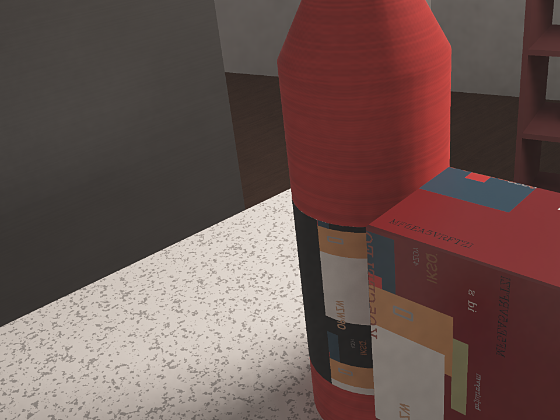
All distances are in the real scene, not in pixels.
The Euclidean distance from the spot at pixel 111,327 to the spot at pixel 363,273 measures 27.2 cm.
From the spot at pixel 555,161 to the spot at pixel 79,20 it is 253.2 cm.
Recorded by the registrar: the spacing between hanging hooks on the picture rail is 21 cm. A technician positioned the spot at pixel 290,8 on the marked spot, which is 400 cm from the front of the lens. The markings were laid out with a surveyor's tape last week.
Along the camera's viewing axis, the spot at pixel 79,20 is 68.8 cm out.
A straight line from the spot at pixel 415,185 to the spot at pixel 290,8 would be 386.5 cm long.
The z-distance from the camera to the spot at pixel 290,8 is 400 cm.
